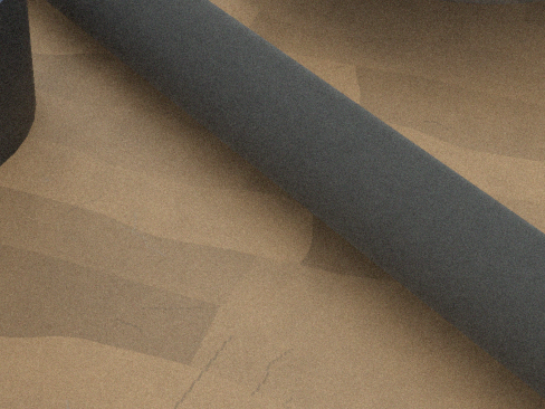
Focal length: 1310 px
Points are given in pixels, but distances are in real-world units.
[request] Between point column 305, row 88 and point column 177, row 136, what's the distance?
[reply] roughly 0.041 m
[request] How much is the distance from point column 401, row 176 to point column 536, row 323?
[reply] roughly 0.042 m
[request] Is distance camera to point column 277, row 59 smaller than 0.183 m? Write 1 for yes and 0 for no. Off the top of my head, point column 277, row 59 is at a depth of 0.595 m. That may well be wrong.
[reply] 0
